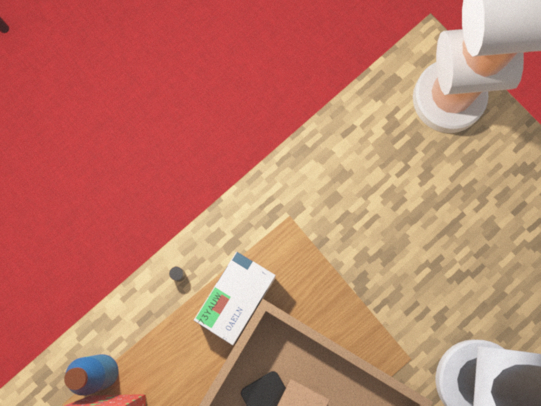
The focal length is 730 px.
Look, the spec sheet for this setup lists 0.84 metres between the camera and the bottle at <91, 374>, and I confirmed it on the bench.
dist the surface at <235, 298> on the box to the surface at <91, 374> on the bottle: 0.193 metres.
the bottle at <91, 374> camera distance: 0.84 metres.
